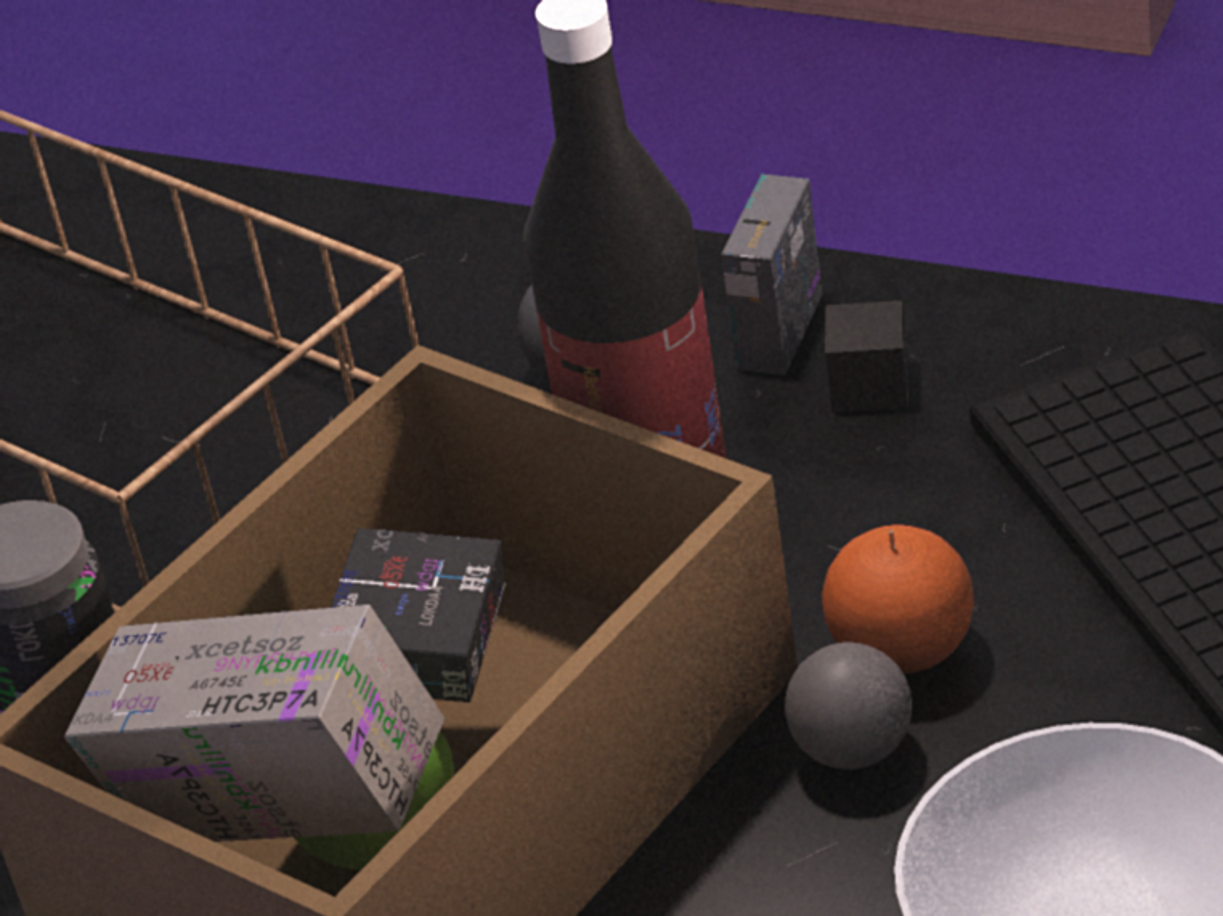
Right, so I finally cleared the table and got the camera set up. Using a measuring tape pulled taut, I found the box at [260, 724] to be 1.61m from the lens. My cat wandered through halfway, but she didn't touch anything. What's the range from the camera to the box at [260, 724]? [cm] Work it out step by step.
Distance from the camera ~ 161.0 cm (from the question)
There's nothing to calculate: the depth is 161.0 cm.
